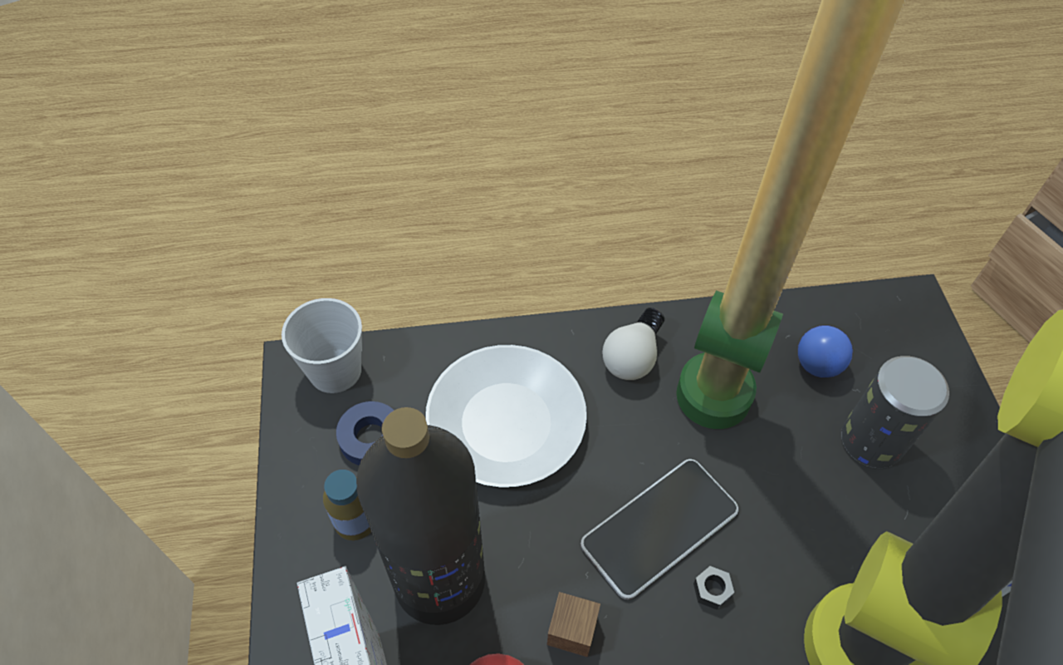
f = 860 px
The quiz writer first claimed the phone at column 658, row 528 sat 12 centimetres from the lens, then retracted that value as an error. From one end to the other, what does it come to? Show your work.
Depth ~ 85.6 cm
Edges: (600, 573), (715, 481)
Span in the image = sqrt((715 - 600)**2 + (573 - 481)**2) = 147 px
Actual span = depth * span in the image / focal length = 85.6 * 147 / 860 = 14.6 cm
